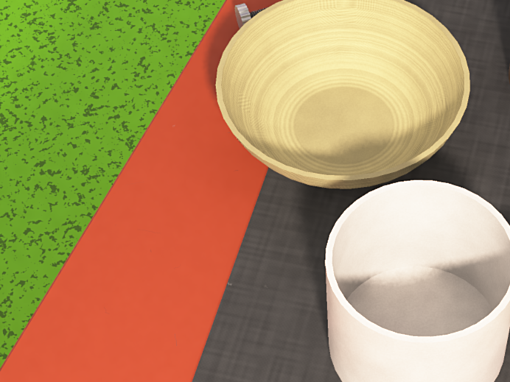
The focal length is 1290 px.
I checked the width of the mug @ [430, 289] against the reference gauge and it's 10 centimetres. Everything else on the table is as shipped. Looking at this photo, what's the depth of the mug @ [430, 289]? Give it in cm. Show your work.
Real size: about 10.0 cm, as given
Edge pixels: (337, 373), (504, 219)
Size in pixels = sqrt((504 - 337)^2 + (373 - 219)^2) = 227 px
Distance from the camera = focal length * real size / size in pixels = 1290 * 10.0 / 227 = 56.8 cm
